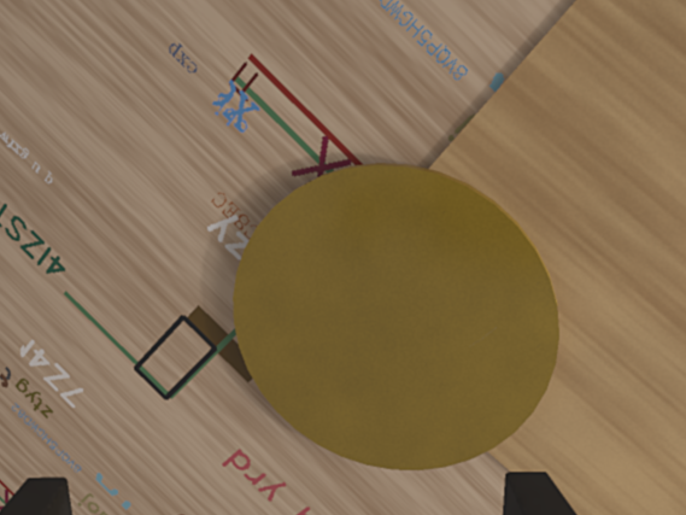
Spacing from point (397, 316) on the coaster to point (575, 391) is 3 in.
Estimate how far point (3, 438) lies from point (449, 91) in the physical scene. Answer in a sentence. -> The vector from point (449, 91) to point (3, 438) has a length of 11.9 in.
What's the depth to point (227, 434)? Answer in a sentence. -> The camera is separated from point (227, 434) by 13 in.
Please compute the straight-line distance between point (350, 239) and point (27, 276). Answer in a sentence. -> A string stretched from point (350, 239) to point (27, 276) would measure 6.7 in.
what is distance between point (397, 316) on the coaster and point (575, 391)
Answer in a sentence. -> Measured point to point, point (397, 316) on the coaster and point (575, 391) are 3 in apart.
